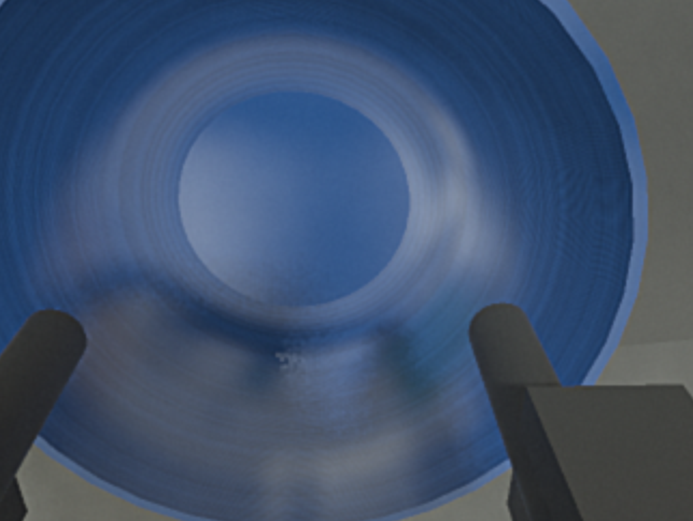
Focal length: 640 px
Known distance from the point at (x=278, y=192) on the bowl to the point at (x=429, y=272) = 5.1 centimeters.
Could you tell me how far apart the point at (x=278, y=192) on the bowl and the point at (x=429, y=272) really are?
5.1 centimeters

